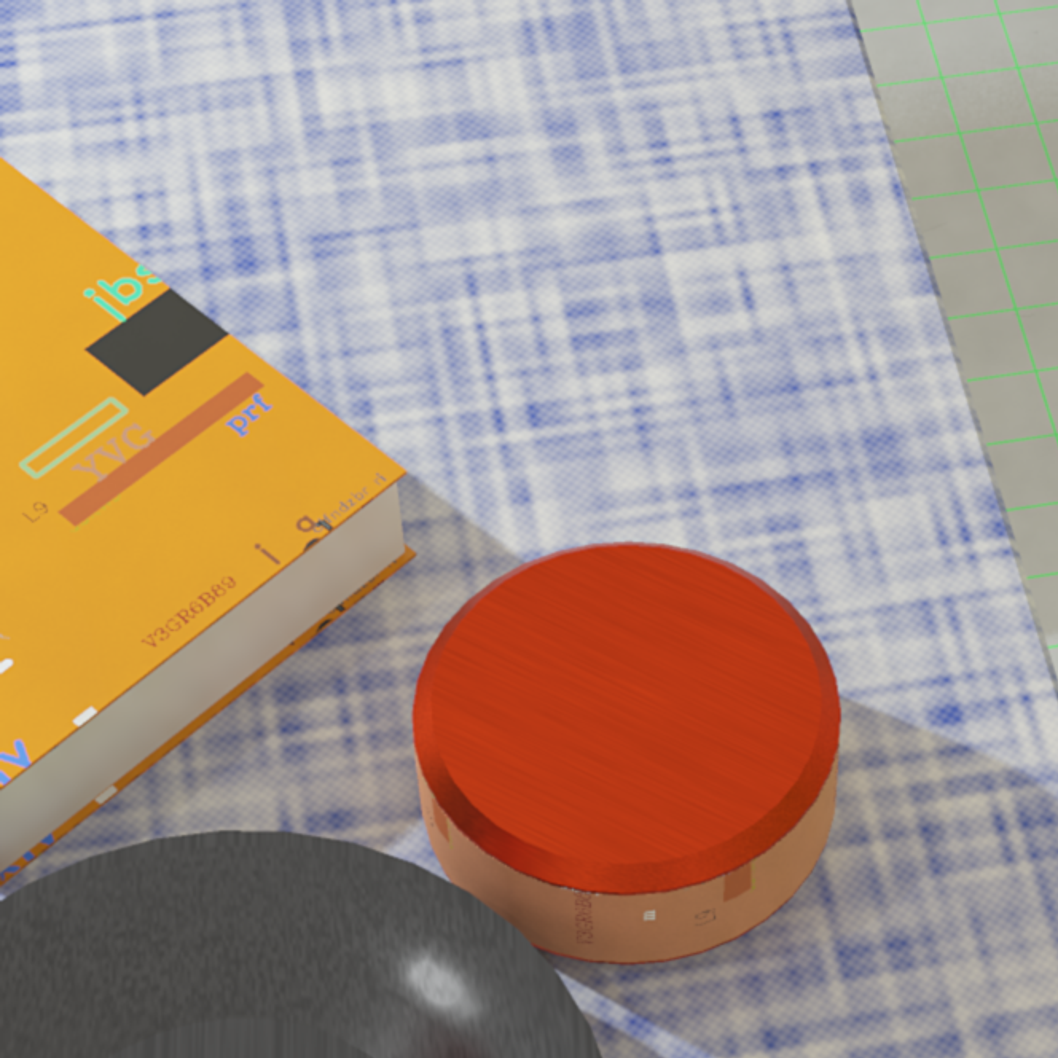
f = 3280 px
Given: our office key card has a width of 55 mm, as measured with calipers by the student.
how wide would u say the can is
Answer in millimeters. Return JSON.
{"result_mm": 83}
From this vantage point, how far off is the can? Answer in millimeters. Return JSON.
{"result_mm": 640}
